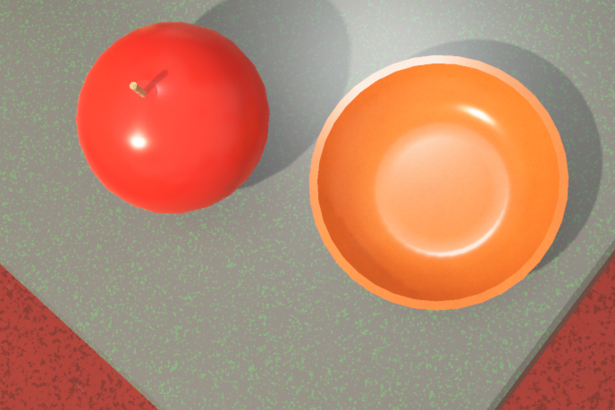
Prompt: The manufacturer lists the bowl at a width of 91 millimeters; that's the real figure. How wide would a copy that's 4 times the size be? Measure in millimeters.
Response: 364 millimeters.

